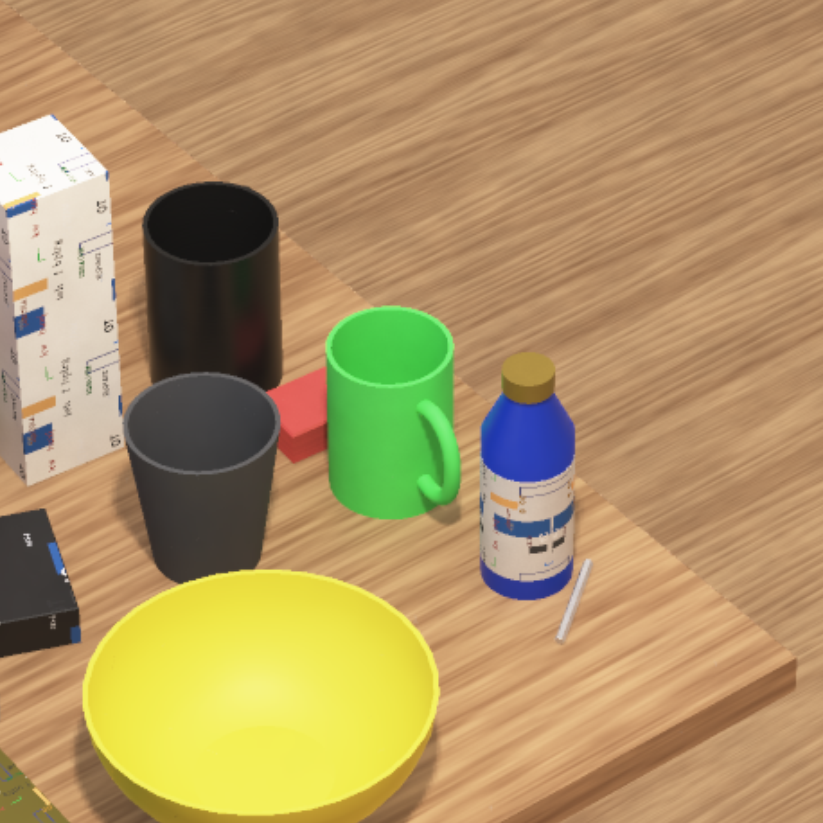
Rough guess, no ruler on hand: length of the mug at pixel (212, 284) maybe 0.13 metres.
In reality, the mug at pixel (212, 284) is 0.08 metres wide.
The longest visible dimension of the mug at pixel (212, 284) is 0.12 metres.
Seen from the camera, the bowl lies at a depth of 2.85 metres.
